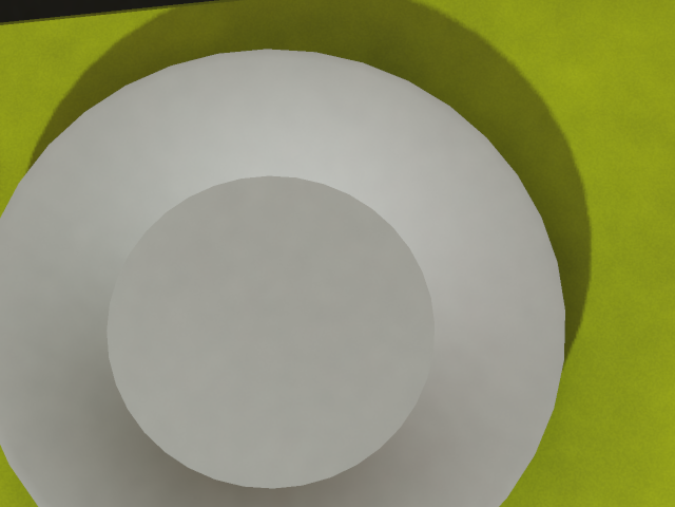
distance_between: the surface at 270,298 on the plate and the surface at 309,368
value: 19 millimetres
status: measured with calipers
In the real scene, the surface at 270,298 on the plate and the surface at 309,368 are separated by 19 millimetres, point to point.
